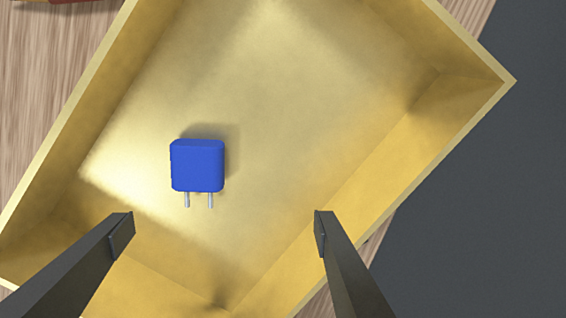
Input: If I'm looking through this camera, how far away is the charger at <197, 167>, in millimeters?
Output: Approximately 247 millimeters
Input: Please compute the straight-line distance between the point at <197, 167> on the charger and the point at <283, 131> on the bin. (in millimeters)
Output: Approximately 73 millimeters
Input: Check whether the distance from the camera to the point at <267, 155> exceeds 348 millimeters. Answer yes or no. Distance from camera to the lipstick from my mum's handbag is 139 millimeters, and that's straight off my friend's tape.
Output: No
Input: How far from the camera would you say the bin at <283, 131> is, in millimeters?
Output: Approximately 266 millimeters
